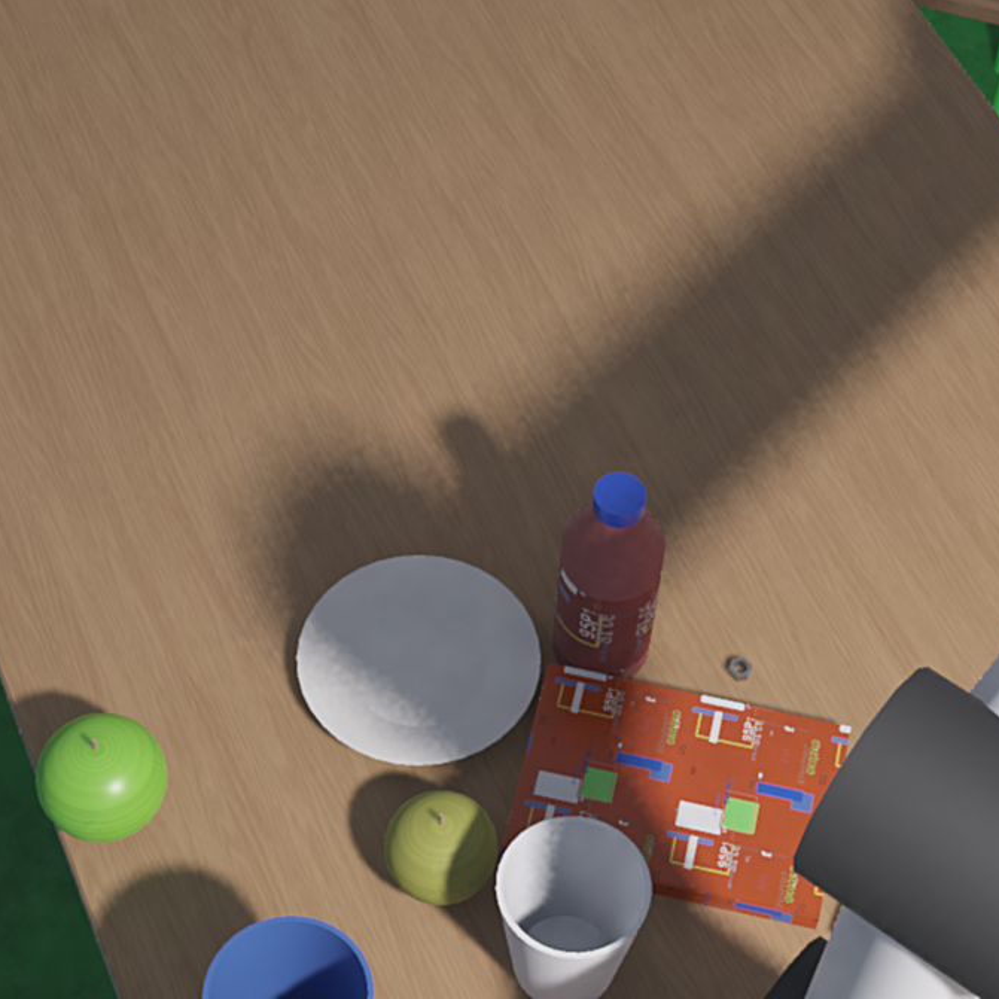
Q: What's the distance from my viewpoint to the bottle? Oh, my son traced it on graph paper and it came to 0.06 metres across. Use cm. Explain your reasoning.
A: Actual span = 6.0 cm (as stated)
Edges: (560, 565), (658, 580)
Span in pixels = sqrt((658 - 560)^2 + (580 - 565)^2) = 99 px
Focal length ≈ 2370 px
Depth = focal length * actual span / span in pixels = 2370 * 6.0 / 99 = 143.6 cm
